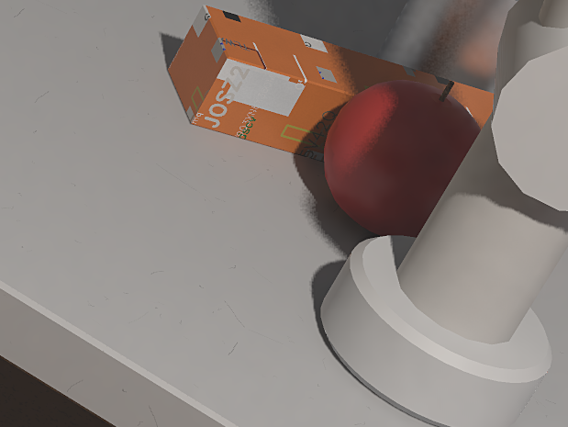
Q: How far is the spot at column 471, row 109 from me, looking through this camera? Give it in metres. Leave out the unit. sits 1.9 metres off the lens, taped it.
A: 1.9
